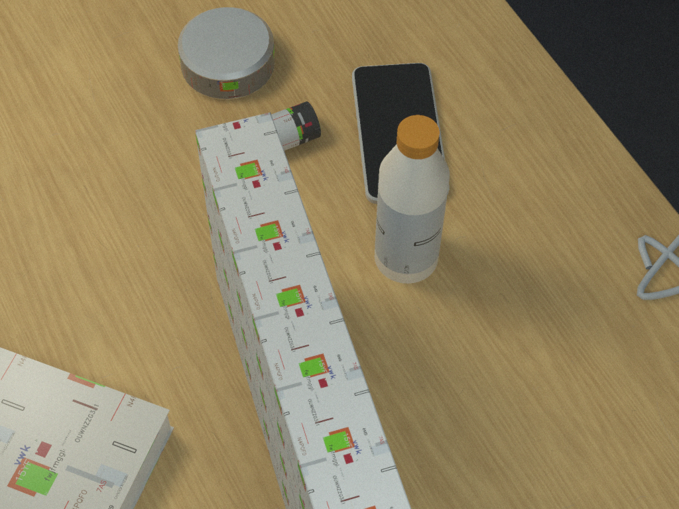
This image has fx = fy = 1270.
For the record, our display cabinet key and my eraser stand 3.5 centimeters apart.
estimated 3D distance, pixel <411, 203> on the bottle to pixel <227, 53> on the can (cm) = 27
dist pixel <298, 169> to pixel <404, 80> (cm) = 13
